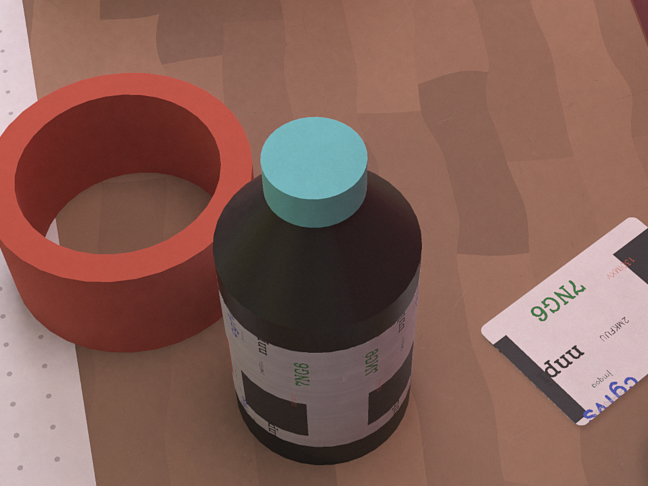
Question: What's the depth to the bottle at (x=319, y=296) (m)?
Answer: 0.343 m.

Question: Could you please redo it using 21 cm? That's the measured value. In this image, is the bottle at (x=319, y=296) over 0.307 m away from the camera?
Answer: No.

